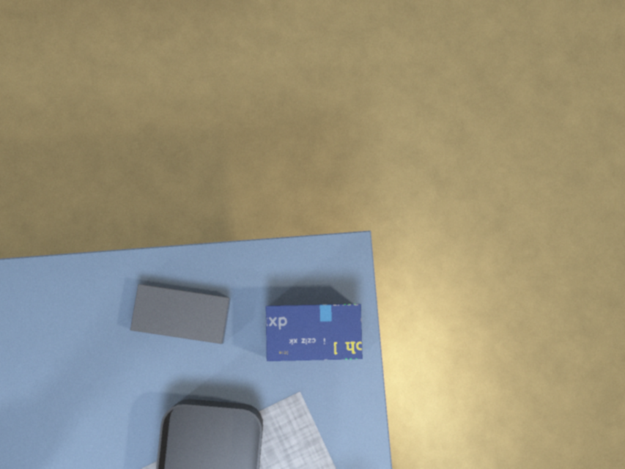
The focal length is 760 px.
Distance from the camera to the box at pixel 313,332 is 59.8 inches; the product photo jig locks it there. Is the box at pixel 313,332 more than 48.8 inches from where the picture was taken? yes
